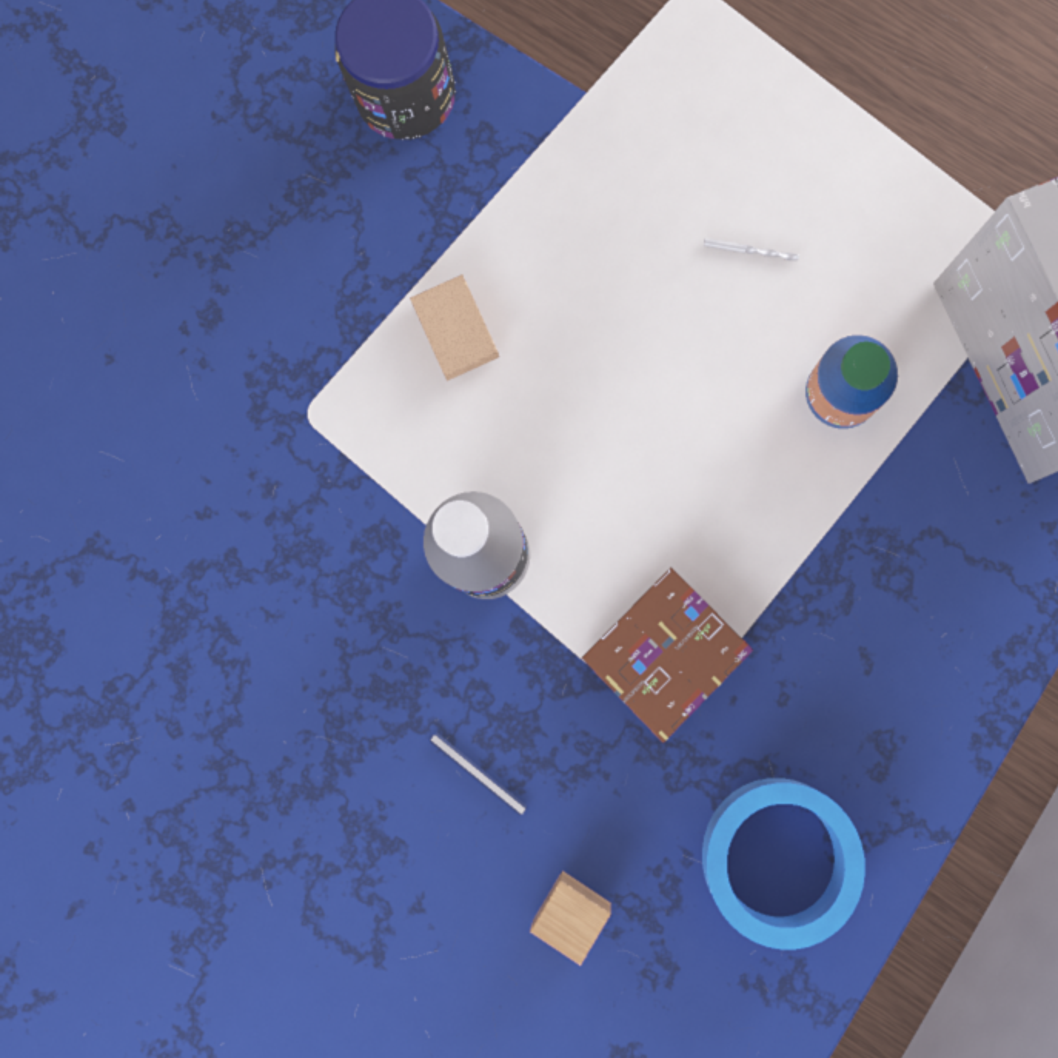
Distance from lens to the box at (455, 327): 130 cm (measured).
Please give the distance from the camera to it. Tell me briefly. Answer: Measured from the camera, the box at (455, 327) is 130 cm away.
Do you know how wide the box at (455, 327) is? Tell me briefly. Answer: The width across the box at (455, 327) works out to 4.6 cm.
